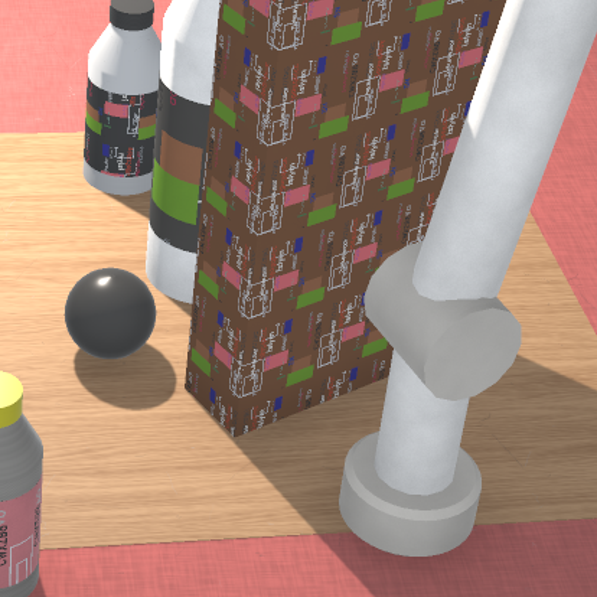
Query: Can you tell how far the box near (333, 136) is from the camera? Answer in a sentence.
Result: The box near (333, 136) has a depth from the camera of 1.027m.
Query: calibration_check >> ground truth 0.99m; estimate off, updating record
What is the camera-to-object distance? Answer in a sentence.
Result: Measured from the camera, the box near (333, 136) is 0.99m away.
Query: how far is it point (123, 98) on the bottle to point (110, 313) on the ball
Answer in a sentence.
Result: The Euclidean distance from point (123, 98) on the bottle to point (110, 313) on the ball measures 0.196m.
